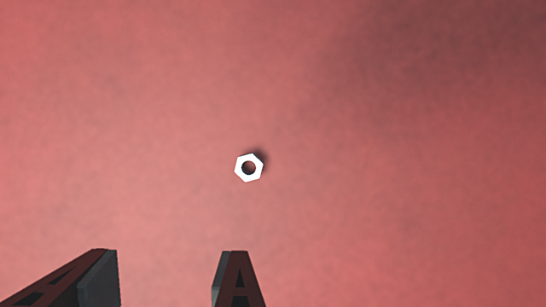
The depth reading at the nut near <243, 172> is 22 centimeters.
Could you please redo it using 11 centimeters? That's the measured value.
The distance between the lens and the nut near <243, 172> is 11 centimeters.
